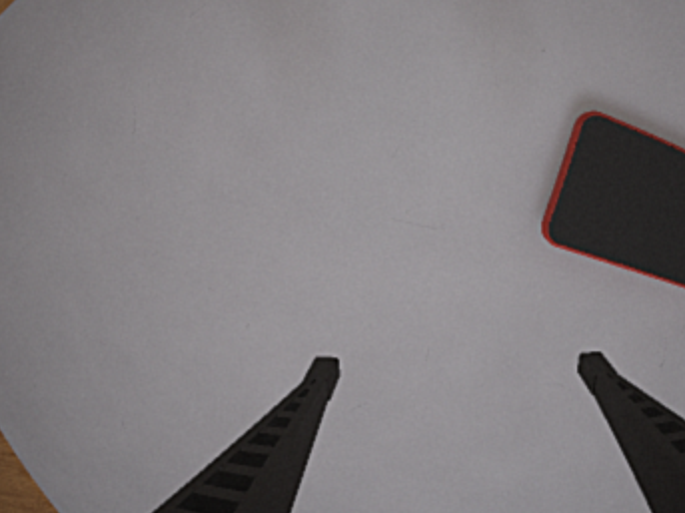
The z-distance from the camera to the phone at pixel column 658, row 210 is 182 mm.
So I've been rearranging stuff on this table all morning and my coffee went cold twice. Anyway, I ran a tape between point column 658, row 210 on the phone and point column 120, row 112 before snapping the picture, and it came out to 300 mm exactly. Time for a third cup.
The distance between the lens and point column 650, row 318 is 205 mm.
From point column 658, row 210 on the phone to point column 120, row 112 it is 300 mm.
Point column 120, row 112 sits 231 mm from the camera.
